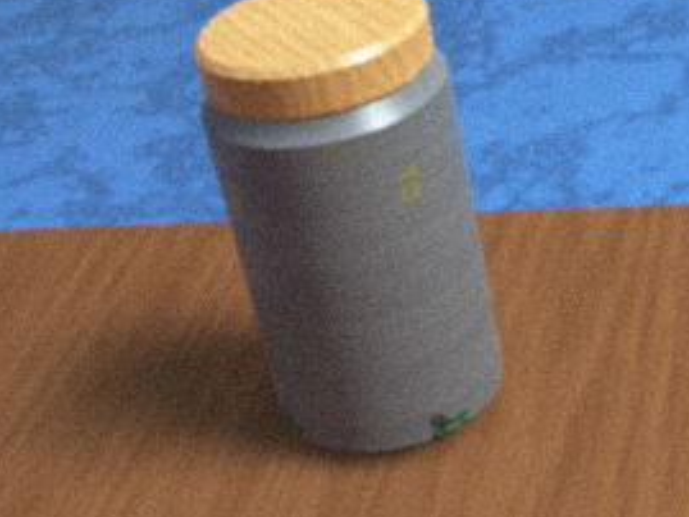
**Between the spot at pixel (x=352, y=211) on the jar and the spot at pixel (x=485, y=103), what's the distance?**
171.6 cm

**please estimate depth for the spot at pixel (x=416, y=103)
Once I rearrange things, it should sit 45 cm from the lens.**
42.8 cm

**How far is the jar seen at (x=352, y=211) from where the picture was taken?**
43.1 cm

